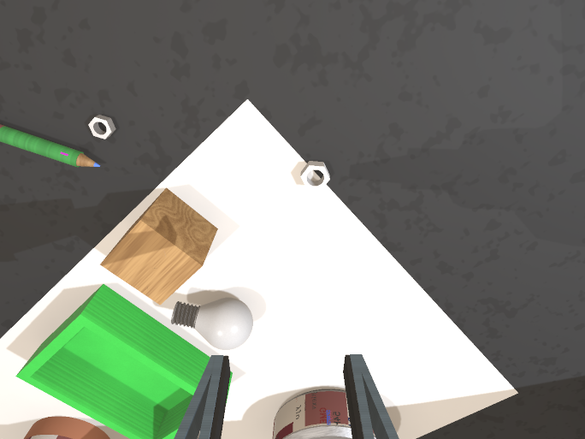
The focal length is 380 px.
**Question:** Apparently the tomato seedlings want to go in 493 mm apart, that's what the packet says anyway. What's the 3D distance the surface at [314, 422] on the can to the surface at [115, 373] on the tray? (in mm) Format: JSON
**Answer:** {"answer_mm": 144}

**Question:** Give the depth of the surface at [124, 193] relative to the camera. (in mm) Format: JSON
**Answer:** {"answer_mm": 207}

